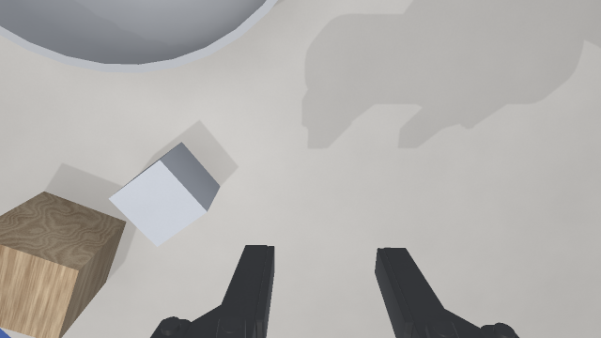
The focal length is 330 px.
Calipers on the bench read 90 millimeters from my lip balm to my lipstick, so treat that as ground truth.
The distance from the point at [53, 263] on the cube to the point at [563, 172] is 275 millimeters.
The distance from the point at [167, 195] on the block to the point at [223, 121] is 49 millimeters.
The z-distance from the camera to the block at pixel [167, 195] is 159 millimeters.
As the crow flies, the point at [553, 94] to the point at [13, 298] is 292 millimeters.
